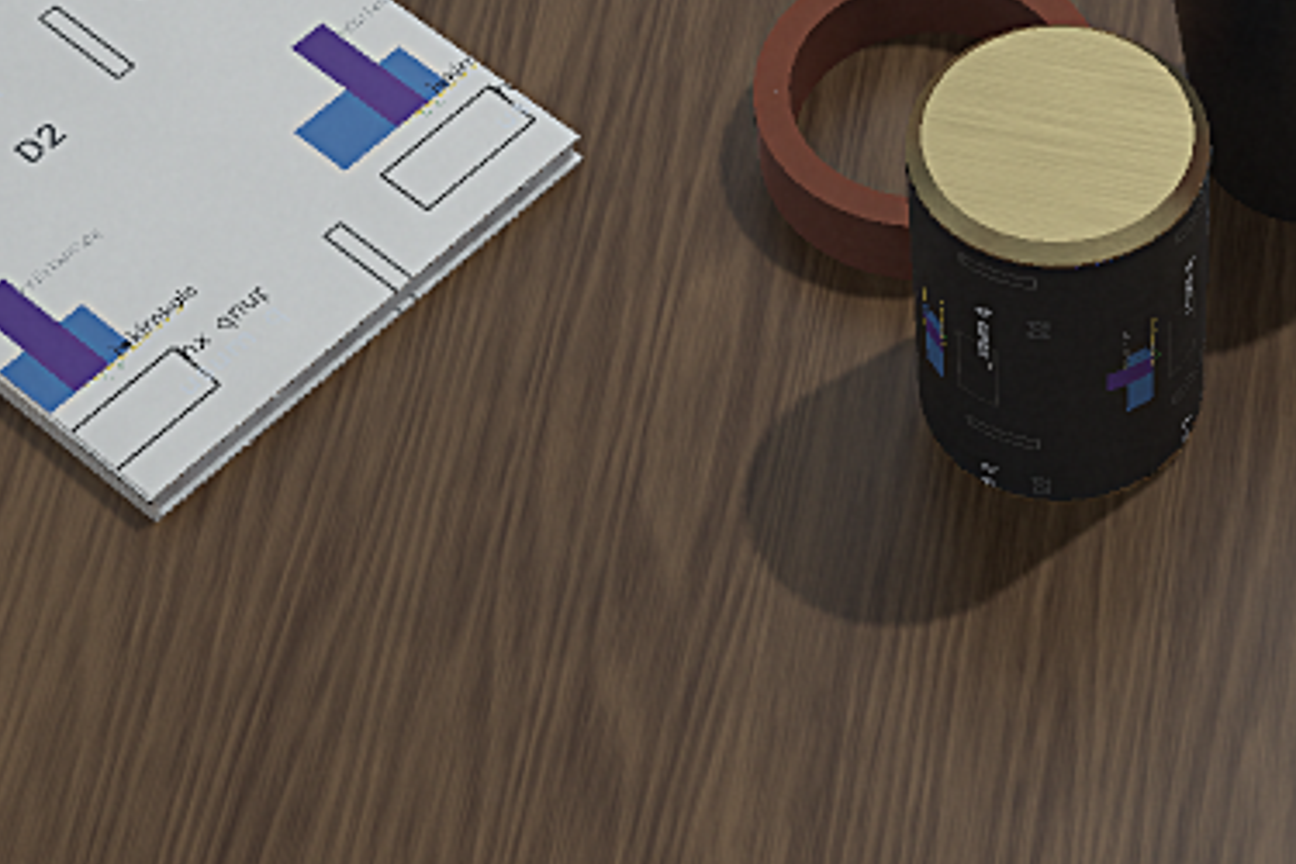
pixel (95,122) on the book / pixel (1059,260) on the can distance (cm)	30.5
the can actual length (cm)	12.4
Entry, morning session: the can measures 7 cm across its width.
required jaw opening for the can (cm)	7
